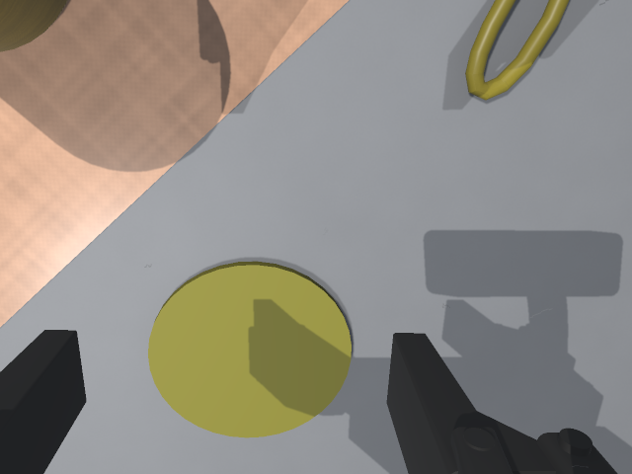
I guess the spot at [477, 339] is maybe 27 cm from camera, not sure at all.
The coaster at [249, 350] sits 22.6 cm from the camera.
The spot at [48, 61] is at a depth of 17.8 cm.
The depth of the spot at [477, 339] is 24.3 cm.
